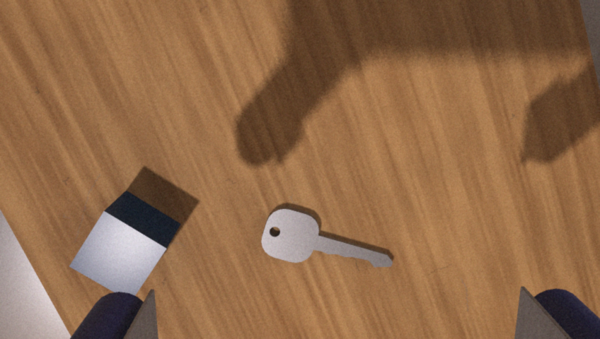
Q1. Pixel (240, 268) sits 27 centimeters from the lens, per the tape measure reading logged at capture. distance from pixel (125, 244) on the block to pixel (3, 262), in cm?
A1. The Euclidean distance from pixel (125, 244) on the block to pixel (3, 262) measures 8.5 cm.

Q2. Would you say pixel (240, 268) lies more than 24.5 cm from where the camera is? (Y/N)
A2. Y

